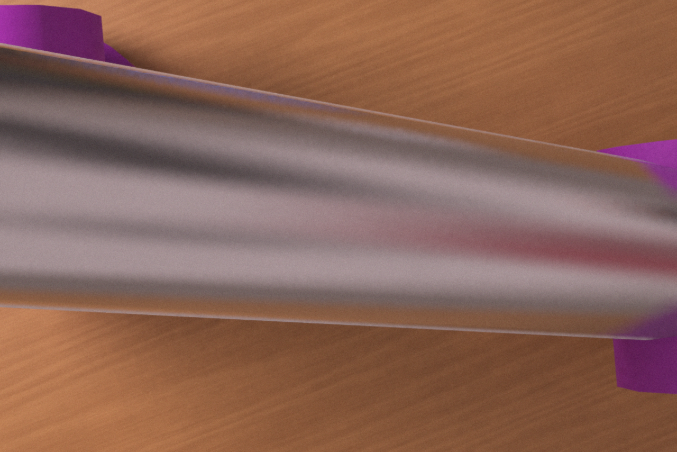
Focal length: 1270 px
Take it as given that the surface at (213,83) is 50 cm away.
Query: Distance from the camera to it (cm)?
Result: The depth is 50 cm.
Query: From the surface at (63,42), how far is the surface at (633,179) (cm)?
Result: Straight line: 30.6 cm.
